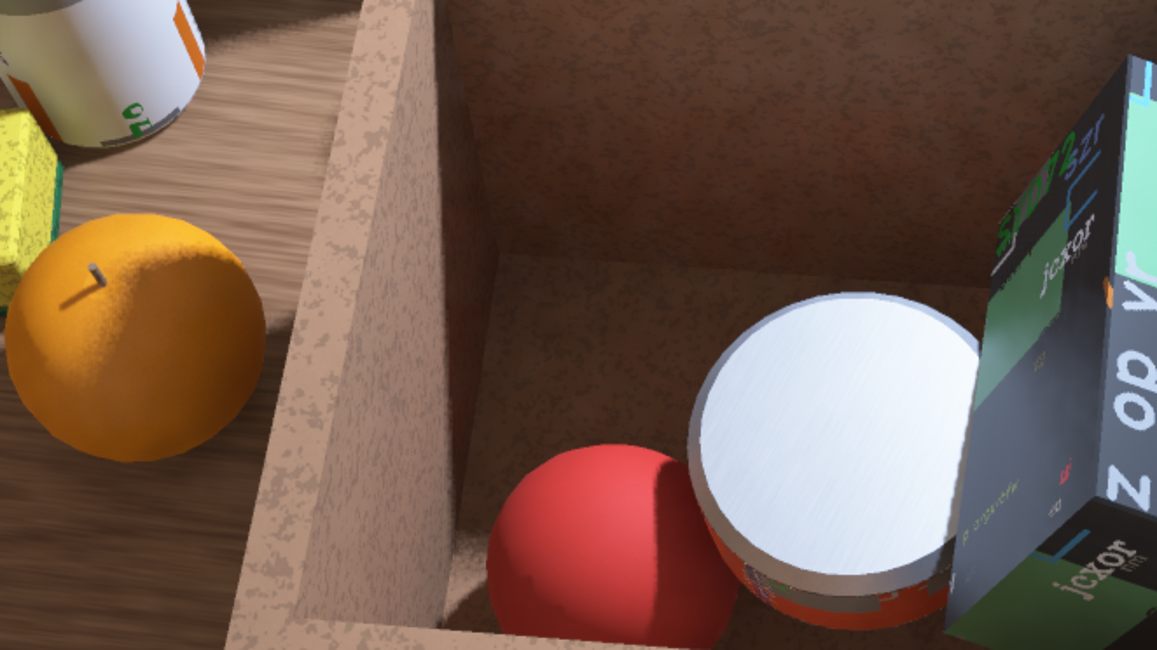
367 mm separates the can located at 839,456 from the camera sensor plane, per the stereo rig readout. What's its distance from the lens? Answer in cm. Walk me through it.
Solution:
Distance = 36.7 cm (your figure)
So the depth is 36.7 cm.
